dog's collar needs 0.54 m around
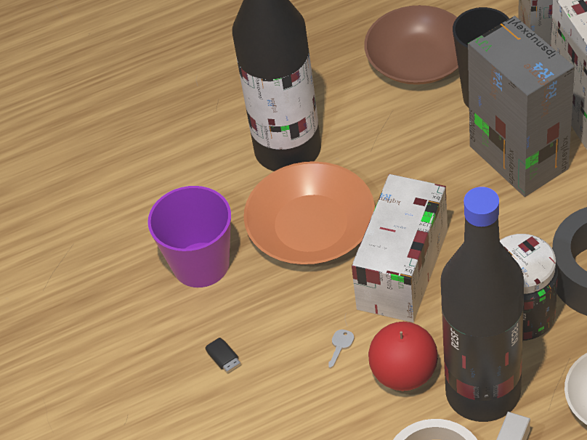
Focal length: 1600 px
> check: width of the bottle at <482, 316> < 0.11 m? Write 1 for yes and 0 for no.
1
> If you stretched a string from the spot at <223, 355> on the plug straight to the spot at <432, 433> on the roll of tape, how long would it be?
0.23 m.
